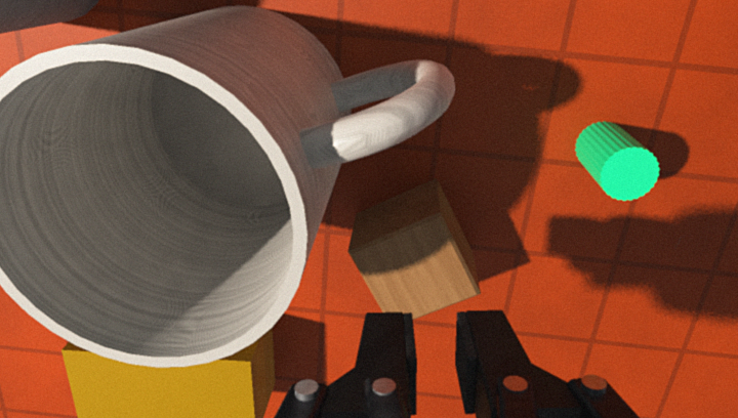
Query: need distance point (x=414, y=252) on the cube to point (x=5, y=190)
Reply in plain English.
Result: About 11.8 centimeters apart.
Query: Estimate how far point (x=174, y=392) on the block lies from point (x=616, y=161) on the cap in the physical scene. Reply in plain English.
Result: Close to 18.3 centimeters.
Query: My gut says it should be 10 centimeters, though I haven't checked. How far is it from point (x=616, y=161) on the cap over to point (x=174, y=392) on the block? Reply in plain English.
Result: approx 18.3 centimeters
